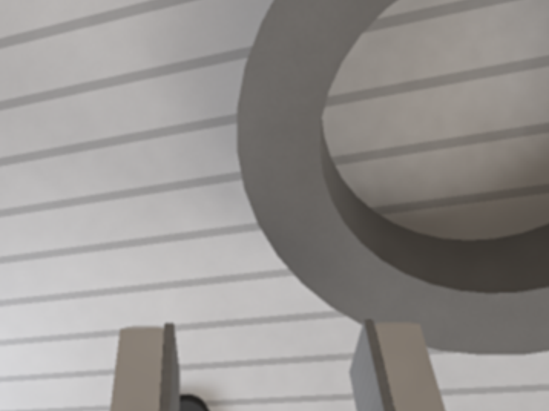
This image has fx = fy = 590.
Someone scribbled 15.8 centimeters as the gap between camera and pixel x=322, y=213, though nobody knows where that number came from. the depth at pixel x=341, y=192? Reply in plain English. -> The camera is 15.1 centimeters from pixel x=341, y=192.
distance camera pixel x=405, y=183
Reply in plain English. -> 16 centimeters, roughly.
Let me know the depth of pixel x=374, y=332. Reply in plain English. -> Approximately 12.3 centimeters.
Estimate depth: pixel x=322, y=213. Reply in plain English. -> I'd estimate 13.9 centimeters.
